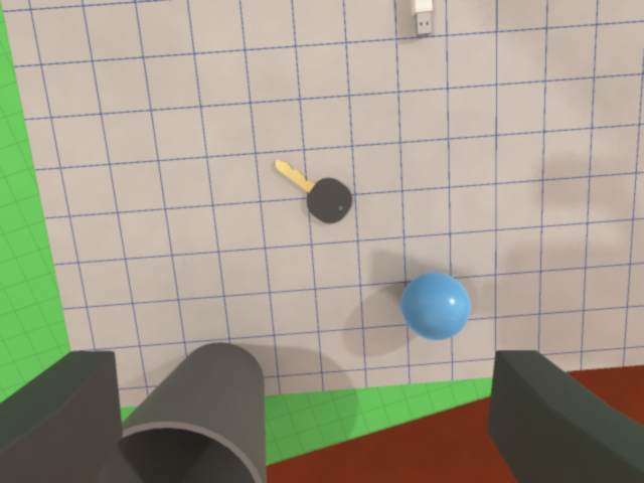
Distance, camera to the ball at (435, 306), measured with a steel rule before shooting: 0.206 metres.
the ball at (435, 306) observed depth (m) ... 0.206
